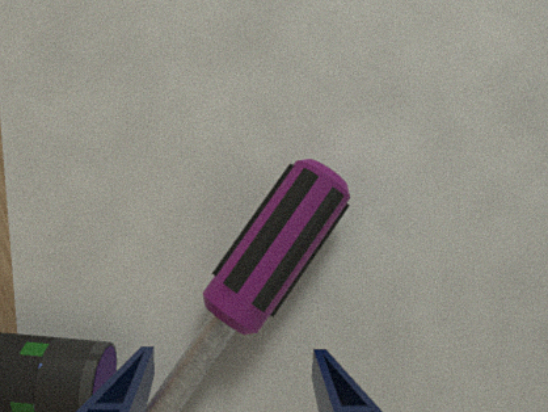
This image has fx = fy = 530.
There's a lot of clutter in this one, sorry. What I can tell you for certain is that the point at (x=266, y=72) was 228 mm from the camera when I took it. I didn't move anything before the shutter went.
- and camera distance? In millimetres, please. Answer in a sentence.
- The distance between the lens and the point at (x=266, y=72) is 228 mm.
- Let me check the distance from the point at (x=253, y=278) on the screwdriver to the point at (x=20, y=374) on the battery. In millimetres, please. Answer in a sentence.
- The vector from the point at (x=253, y=278) on the screwdriver to the point at (x=20, y=374) on the battery has a length of 88 mm.
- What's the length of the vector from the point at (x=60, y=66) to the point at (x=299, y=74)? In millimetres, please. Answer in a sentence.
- The Euclidean distance from the point at (x=60, y=66) to the point at (x=299, y=74) measures 105 mm.
